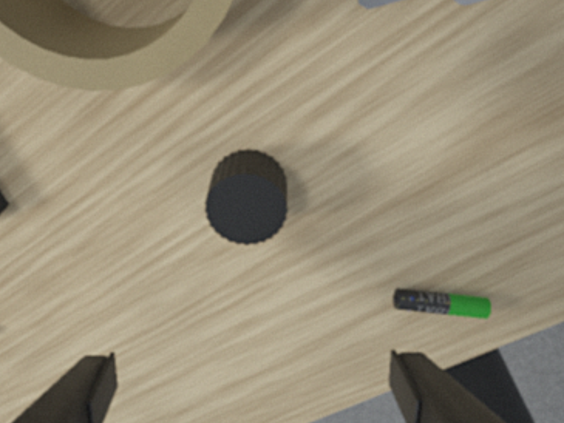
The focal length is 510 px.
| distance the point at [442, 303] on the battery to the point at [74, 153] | 183 millimeters |
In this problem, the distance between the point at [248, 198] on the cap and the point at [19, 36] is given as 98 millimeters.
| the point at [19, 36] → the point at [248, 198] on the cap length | 98 millimeters |
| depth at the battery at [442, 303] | 250 millimeters |
